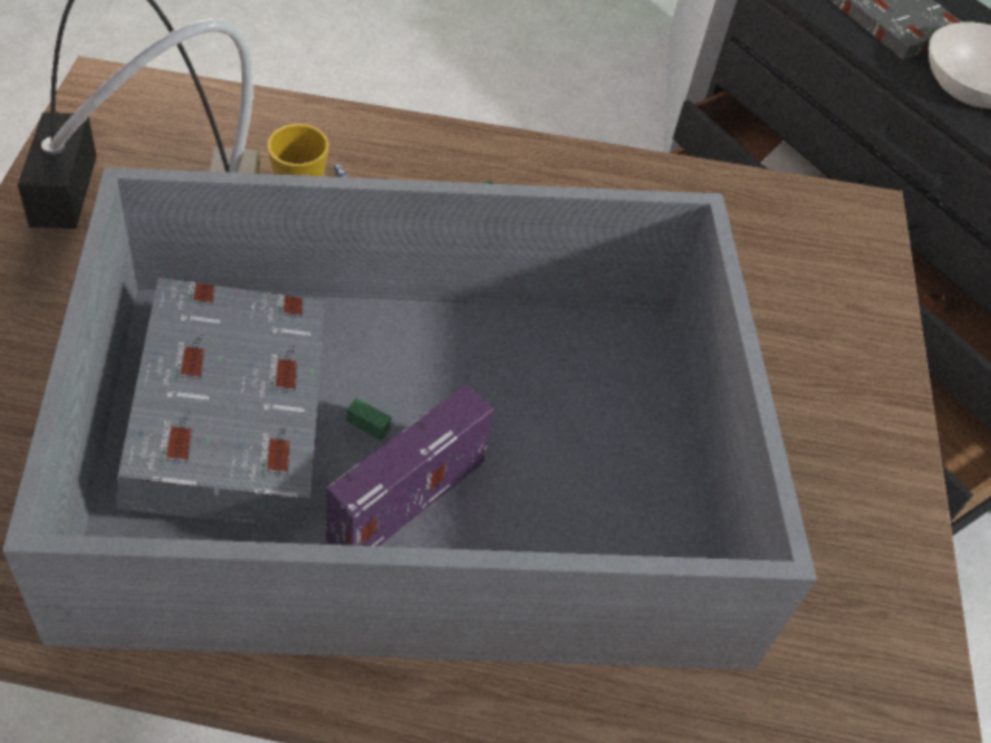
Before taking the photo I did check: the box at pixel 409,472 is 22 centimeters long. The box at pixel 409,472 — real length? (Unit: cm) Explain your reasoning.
Real size = 22.0 cm (your figure)
No estimate is needed, so the answer is 22.0 cm.
